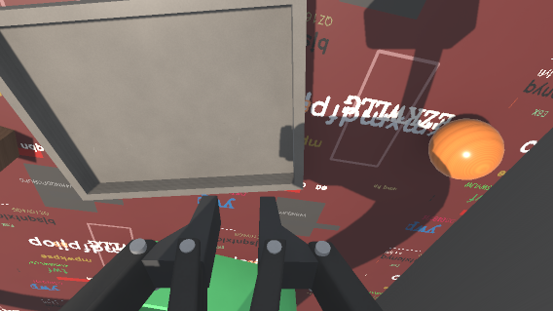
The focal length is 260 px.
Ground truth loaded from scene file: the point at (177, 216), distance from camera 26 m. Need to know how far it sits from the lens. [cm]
Roughly 26 centimeters. The 26 m figure must have the wrong number or unit.
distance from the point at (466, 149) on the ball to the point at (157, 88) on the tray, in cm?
20.4 centimeters
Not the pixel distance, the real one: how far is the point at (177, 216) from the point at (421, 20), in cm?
25.2 centimeters
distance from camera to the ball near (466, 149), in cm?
16.9 centimeters
